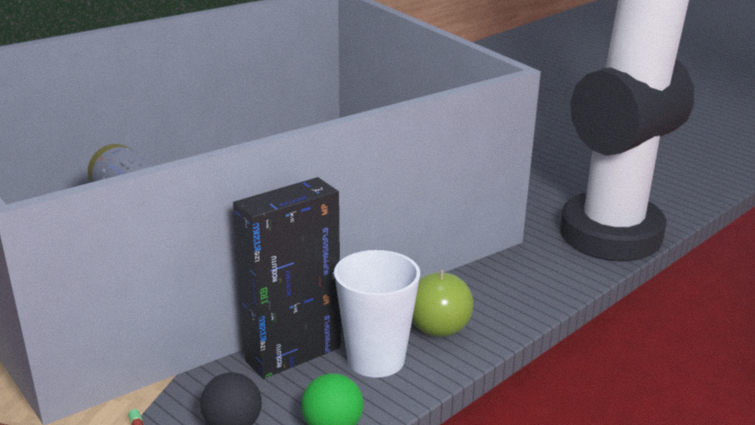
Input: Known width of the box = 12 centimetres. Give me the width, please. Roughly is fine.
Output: 12 centimetres.
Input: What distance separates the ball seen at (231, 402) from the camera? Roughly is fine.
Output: 112 centimetres.
